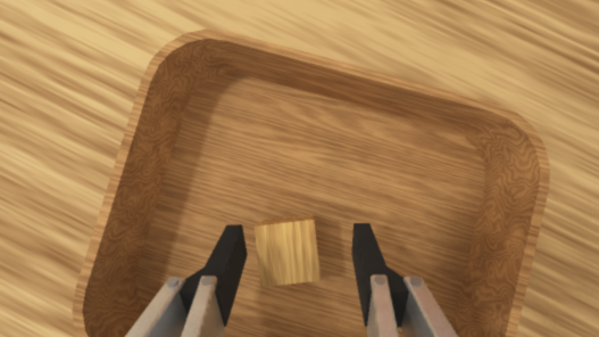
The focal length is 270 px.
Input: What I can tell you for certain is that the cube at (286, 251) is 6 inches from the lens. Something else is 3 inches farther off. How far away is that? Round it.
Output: 9 inches
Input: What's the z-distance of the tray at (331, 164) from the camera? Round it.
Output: approximately 7 inches
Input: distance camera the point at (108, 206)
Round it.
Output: approximately 6 inches
